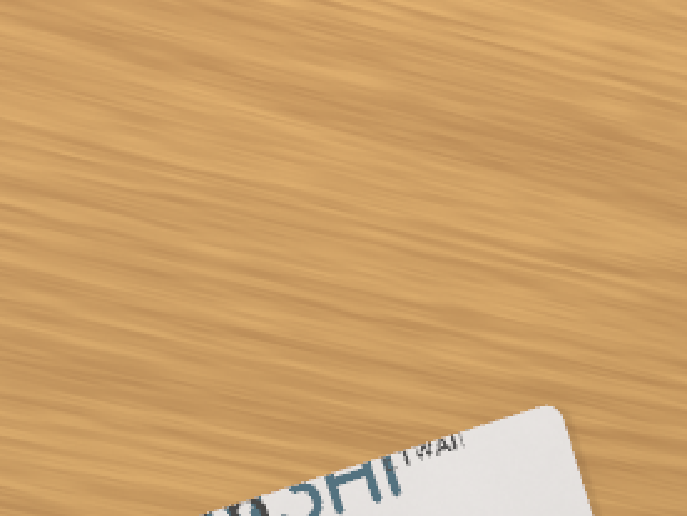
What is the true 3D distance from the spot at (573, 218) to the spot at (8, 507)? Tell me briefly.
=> Around 116 millimeters, point to point.
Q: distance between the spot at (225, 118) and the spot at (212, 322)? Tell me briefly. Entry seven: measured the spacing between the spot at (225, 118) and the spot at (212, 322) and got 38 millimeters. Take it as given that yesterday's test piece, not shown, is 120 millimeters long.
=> Using the given value, 38 millimeters.
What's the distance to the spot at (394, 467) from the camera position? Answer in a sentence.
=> That's 241 millimeters.
